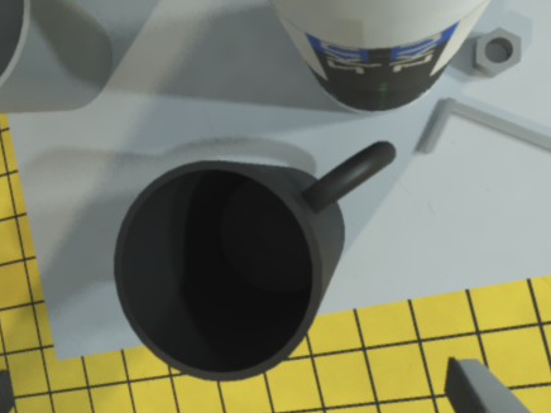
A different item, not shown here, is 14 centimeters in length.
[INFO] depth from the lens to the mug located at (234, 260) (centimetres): 25
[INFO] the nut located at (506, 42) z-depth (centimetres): 21
